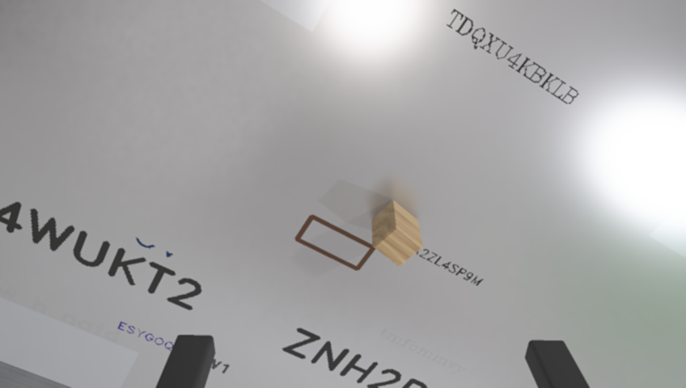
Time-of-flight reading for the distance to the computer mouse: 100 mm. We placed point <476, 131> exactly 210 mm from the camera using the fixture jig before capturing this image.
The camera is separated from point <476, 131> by 210 mm.
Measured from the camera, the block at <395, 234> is 209 mm away.
